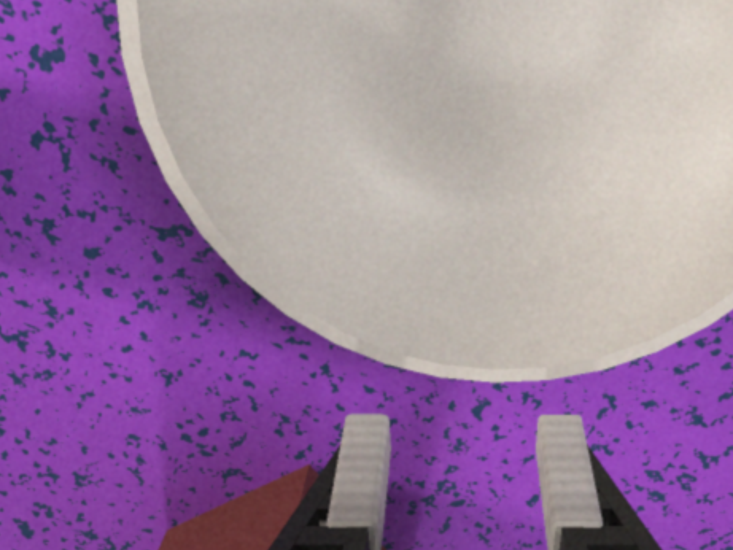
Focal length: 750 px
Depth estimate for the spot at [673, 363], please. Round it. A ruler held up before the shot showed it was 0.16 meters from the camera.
0.16 meters
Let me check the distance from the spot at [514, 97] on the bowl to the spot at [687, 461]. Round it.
Approximately 0.1 meters
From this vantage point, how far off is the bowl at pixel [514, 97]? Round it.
Approximately 0.13 meters
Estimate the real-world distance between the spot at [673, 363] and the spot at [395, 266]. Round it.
Approximately 0.07 meters
